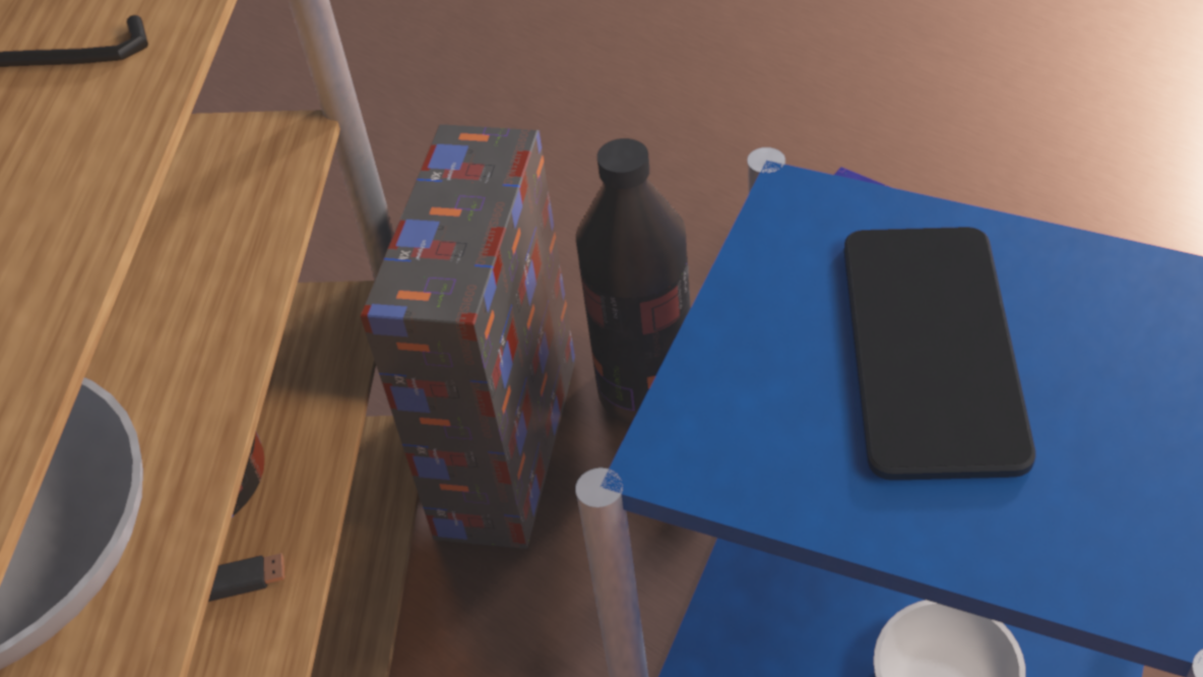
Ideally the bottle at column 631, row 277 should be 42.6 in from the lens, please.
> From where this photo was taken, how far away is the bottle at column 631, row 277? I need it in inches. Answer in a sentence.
That's 31.4 in.
